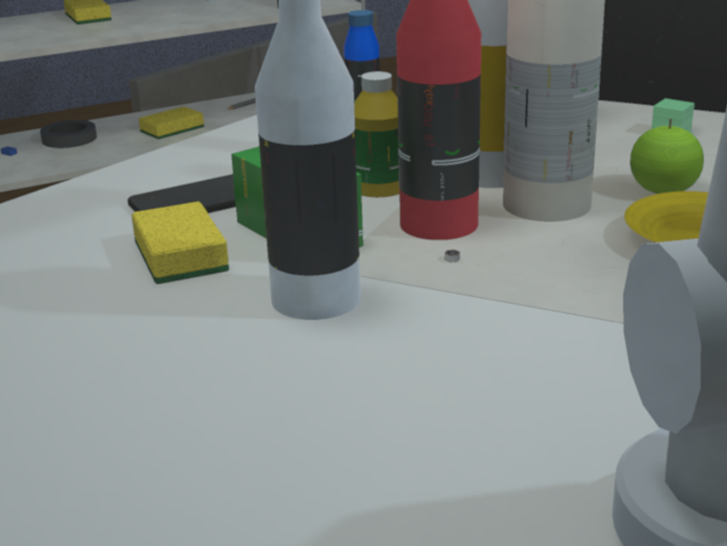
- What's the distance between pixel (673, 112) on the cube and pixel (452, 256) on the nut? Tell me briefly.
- approx 42 cm
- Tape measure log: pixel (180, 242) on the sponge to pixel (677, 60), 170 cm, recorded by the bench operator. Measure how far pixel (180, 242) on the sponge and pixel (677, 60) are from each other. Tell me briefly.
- 170 cm
